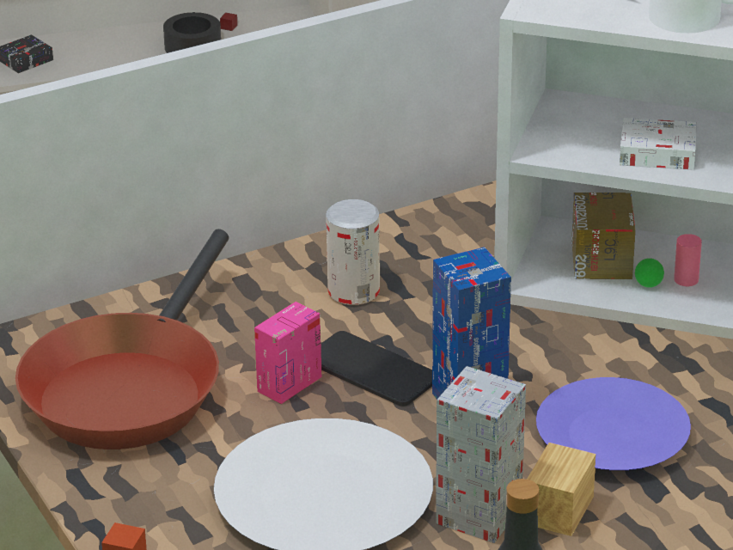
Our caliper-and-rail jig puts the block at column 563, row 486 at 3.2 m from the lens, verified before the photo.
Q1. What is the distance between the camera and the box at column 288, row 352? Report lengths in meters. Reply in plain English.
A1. The depth is 3.46 m.

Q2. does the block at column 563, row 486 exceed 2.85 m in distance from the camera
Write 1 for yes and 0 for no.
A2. 1

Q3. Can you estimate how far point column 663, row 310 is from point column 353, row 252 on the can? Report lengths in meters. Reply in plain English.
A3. It comes to 0.49 m.

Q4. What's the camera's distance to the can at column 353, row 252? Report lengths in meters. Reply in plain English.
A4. The depth is 3.65 m.

